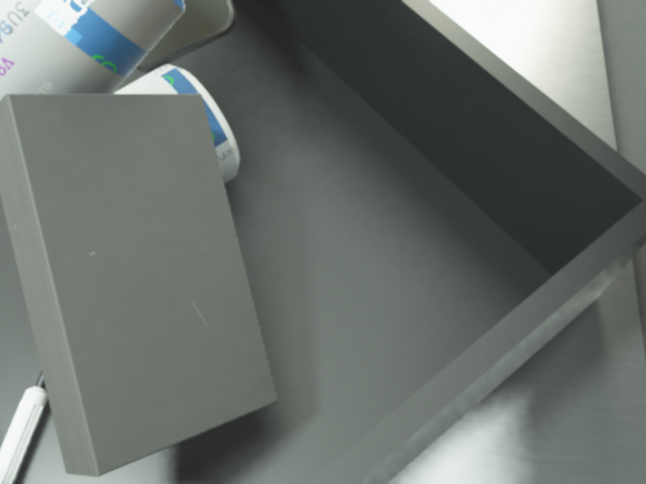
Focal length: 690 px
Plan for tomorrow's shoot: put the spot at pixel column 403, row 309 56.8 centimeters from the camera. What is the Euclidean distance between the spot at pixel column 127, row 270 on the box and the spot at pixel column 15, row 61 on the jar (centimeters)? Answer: around 11.2 centimeters
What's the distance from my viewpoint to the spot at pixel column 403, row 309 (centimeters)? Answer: around 45 centimeters
